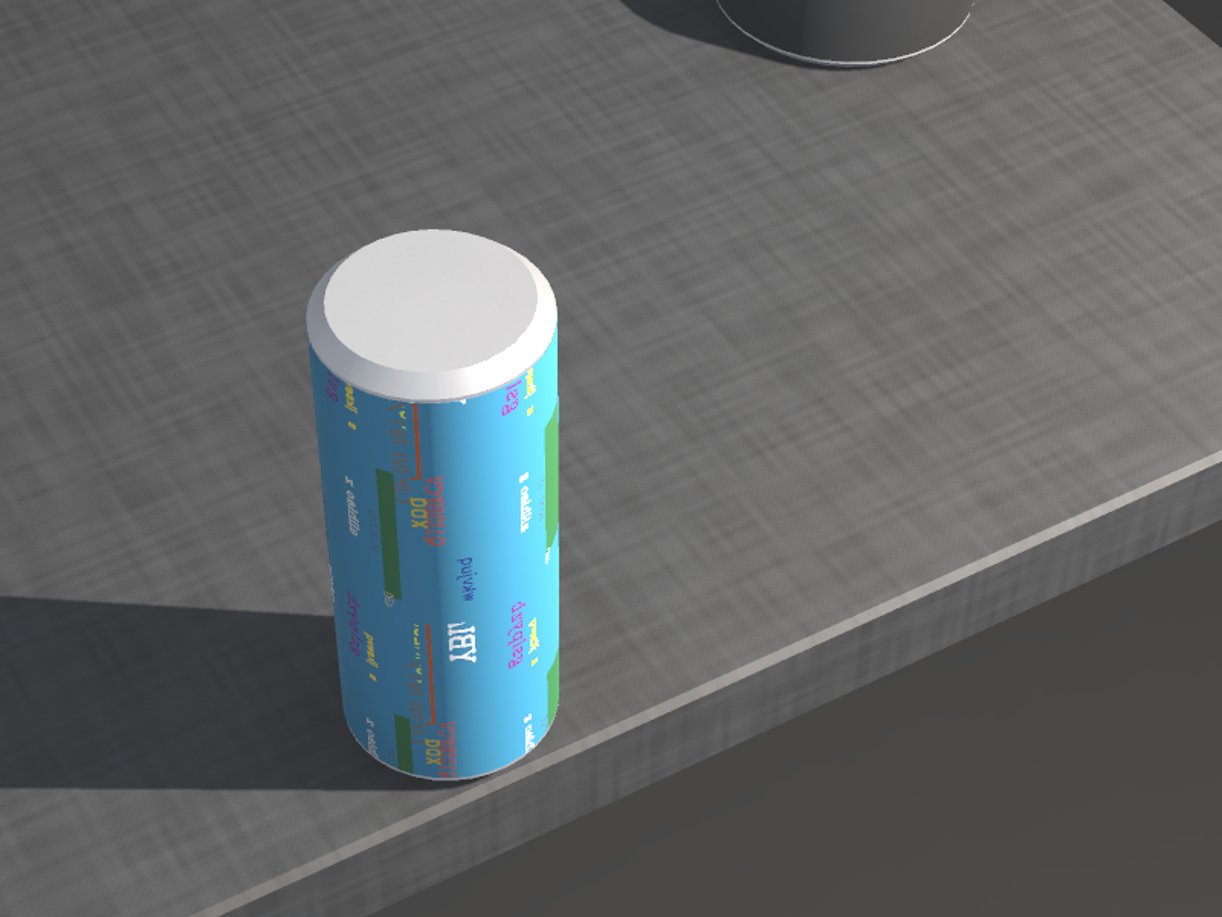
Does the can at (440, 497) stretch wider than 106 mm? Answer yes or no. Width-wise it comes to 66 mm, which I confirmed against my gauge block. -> No.
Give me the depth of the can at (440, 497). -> 720 mm.
